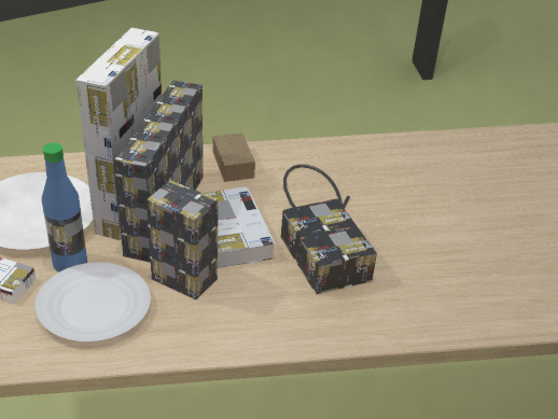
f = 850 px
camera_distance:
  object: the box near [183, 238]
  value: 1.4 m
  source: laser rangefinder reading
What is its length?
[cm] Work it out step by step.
Depth = 140.0 cm (your figure)
Edges: (182, 185), (182, 293)
Apparent size = 293 - 185 = 108 px
True size = depth * apparent size / focal length = 140.0 * 108 / 850 = 17.8 cm
